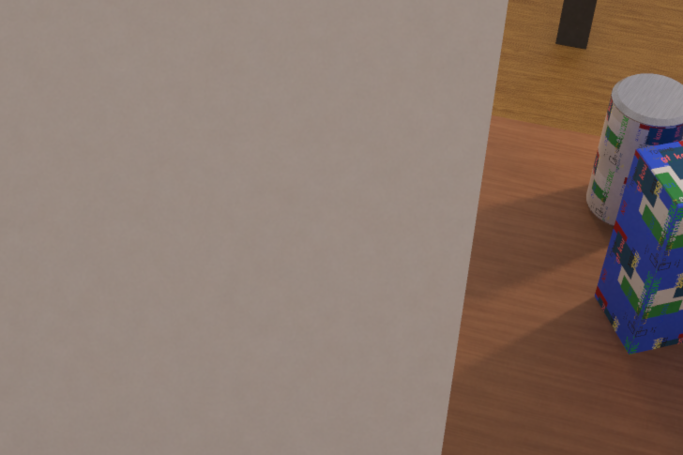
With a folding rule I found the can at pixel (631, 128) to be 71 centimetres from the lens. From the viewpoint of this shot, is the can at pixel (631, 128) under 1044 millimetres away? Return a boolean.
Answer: True
